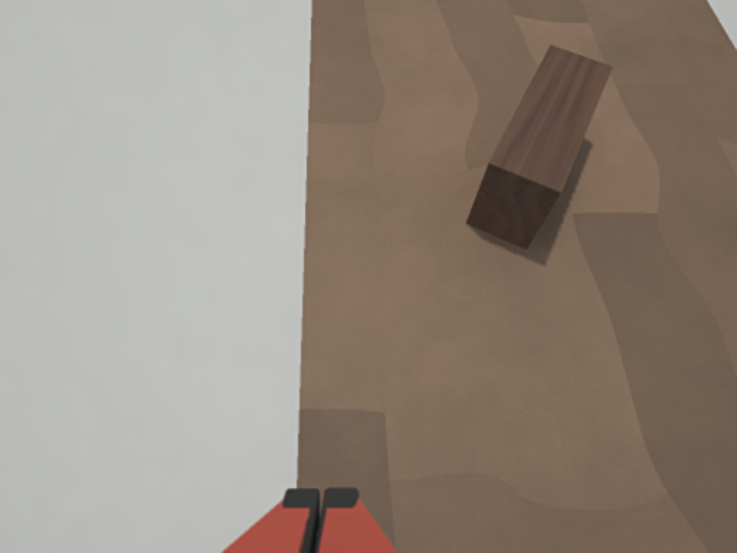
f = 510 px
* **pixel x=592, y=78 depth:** 18.7 centimeters
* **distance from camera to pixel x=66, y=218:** 18.6 centimeters
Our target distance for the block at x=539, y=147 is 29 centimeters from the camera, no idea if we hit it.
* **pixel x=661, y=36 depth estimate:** 25.7 centimeters
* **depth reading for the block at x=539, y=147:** 16.8 centimeters
